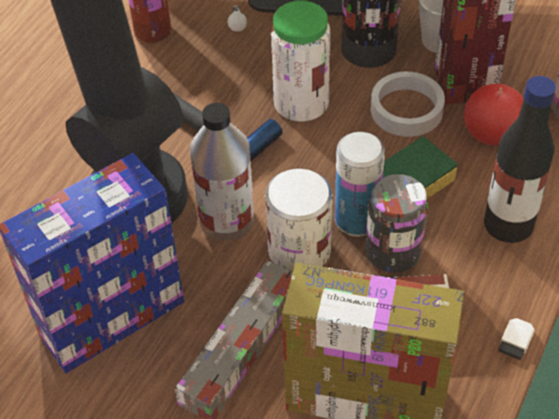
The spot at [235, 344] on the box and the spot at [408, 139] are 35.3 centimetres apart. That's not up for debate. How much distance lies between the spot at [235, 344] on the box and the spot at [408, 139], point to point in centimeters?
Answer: It's 35.3 centimetres.
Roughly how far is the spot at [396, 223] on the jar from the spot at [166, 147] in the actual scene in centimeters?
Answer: 31.8 centimetres
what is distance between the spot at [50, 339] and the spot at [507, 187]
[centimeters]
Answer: 47.6 centimetres
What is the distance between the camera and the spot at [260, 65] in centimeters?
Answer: 132.4 centimetres from the camera.
